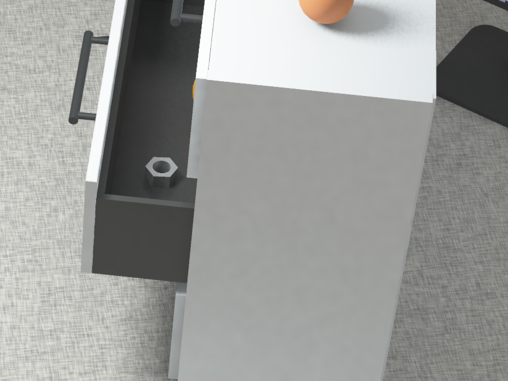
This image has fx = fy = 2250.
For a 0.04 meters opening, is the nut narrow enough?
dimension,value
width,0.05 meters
No
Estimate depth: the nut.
3.5 meters
